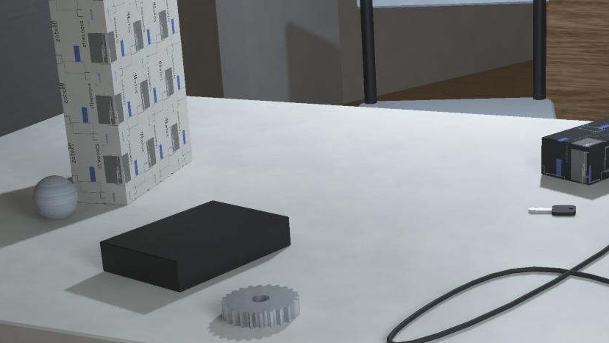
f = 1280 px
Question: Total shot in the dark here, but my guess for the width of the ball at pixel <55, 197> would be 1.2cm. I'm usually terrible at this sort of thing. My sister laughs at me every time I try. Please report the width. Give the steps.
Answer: Distance from the camera ≈ 122.5 cm
Endpoints: (32, 197), (77, 197)
Size in pixels = 77 − 32 = 45 px
Real size = distance from the camera × size in pixels ÷ focal length = 122.5 × 45 ÷ 1280 = 4.3 cm
